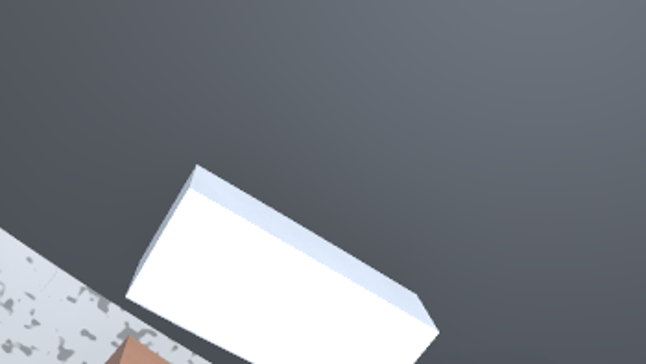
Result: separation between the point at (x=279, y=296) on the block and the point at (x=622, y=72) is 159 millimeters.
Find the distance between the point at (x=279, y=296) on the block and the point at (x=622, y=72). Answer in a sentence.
Taking depth into account, the point at (x=279, y=296) on the block and the point at (x=622, y=72) are 159 millimeters apart.
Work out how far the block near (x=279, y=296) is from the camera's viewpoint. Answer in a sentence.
The camera is separated from the block near (x=279, y=296) by 168 millimeters.
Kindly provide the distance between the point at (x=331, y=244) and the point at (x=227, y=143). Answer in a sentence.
Taking depth into account, the point at (x=331, y=244) and the point at (x=227, y=143) are 51 millimeters apart.
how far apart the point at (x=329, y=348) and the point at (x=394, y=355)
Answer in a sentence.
The 3D distance between the point at (x=329, y=348) and the point at (x=394, y=355) comes to 23 millimeters.
